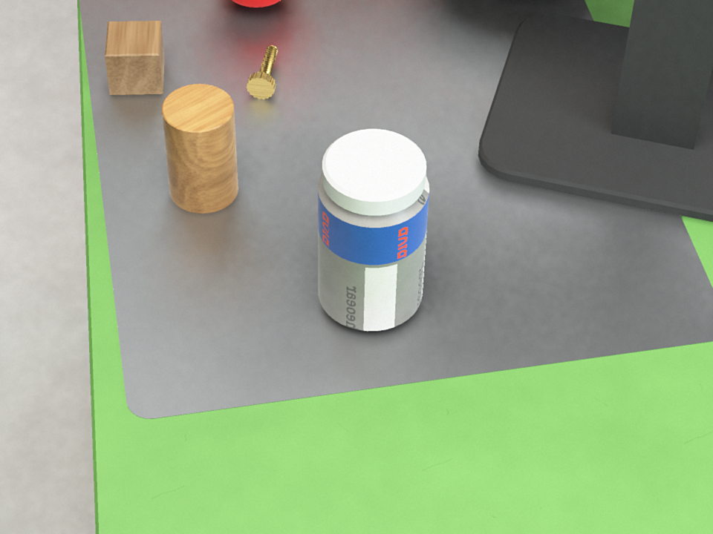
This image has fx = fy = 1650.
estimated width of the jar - 0.061 m
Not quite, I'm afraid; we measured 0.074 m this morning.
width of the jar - 0.074 m
